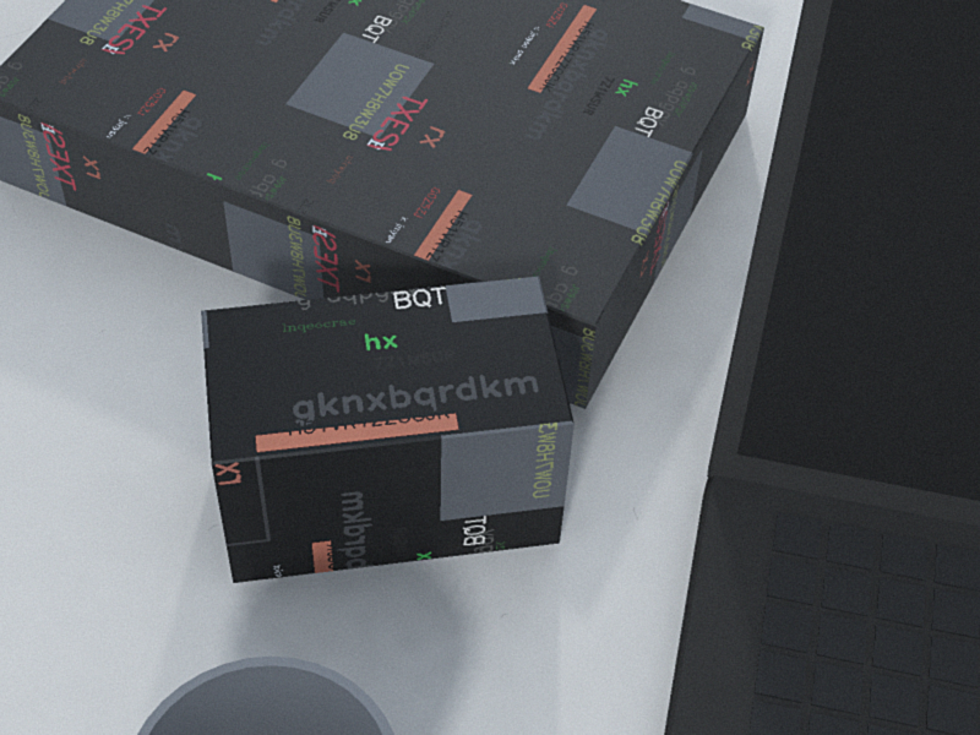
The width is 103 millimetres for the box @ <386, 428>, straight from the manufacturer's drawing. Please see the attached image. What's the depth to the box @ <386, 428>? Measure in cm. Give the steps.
True span ~ 10.3 cm (as stated)
Edge pixels: (211, 447), (570, 409)
Apparent span = sqrt((570 - 211)**2 + (447 - 409)**2) = 361 px
Focal length ~ 1630 px
Distance = focal length * true span / apparent span = 1630 * 10.3 / 361 = 46.5 cm
